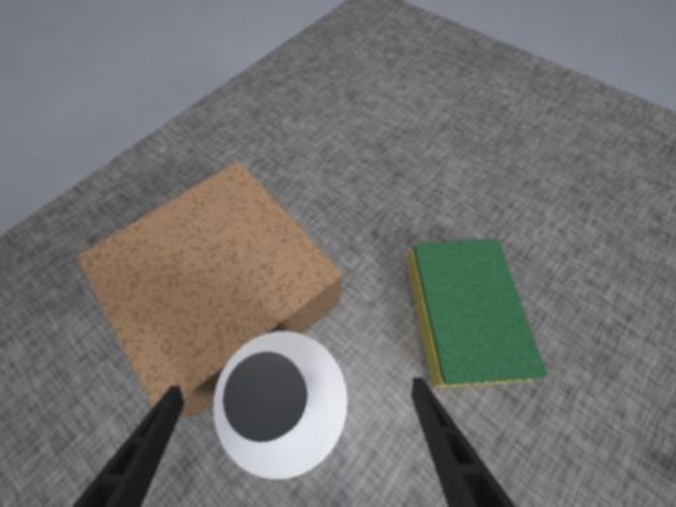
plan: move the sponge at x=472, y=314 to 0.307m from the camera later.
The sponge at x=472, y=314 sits 0.253m from the camera.
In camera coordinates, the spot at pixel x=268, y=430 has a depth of 0.108m.
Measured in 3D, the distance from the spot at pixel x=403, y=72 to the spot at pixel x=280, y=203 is 0.254m.
